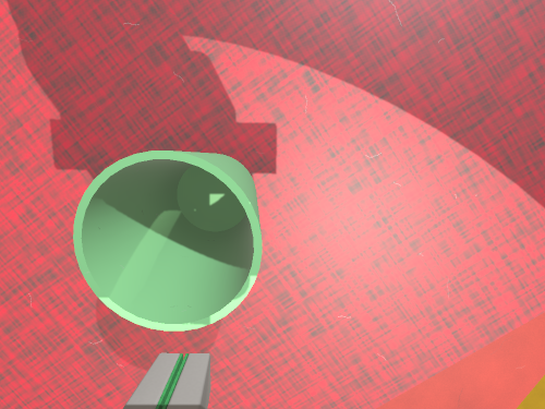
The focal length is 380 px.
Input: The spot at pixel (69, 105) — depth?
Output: 8.3 inches, roughly.
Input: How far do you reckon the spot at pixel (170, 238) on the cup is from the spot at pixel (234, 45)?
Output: About 4.2 inches apart.
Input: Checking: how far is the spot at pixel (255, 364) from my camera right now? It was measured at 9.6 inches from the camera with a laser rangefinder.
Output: It's 9.6 inches.
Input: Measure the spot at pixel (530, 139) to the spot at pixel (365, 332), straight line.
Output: It comes to 5.7 inches.
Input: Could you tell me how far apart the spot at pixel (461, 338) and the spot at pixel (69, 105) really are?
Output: It comes to 10.5 inches.
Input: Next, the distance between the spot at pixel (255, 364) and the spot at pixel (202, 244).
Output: I get 3.6 inches.
